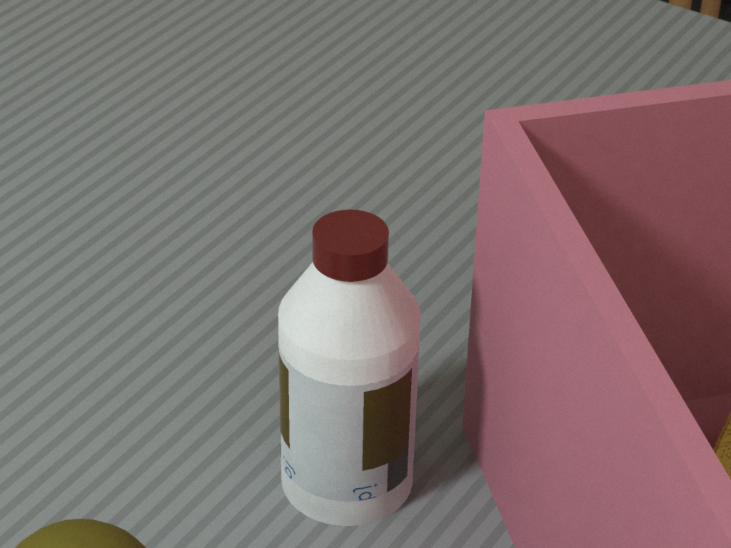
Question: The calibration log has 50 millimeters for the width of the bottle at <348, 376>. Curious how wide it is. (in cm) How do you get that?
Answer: Actual size ≈ 5.0 cm (given)
No estimate is needed, so the answer is 5.0 cm.
